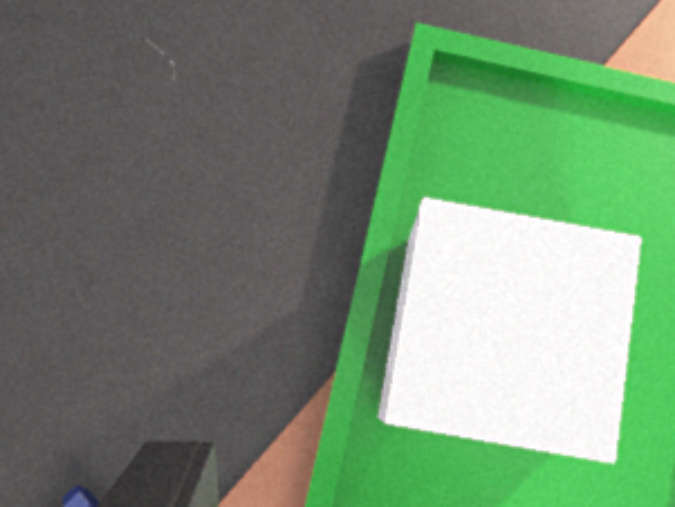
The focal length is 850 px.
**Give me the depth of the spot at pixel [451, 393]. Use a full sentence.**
Relative to the camera, the spot at pixel [451, 393] sits at a depth of 0.21 metres.

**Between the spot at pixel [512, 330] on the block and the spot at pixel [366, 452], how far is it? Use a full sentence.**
The distance from the spot at pixel [512, 330] on the block to the spot at pixel [366, 452] is 0.07 metres.

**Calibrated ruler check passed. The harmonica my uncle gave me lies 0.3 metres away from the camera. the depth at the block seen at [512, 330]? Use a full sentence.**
Measured from the camera, the block seen at [512, 330] is 0.21 metres away.

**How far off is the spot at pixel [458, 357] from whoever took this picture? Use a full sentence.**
In camera coordinates, the spot at pixel [458, 357] has a depth of 0.21 metres.

